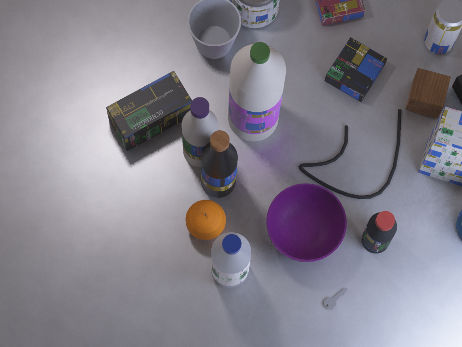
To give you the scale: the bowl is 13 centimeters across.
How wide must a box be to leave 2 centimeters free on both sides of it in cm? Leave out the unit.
17
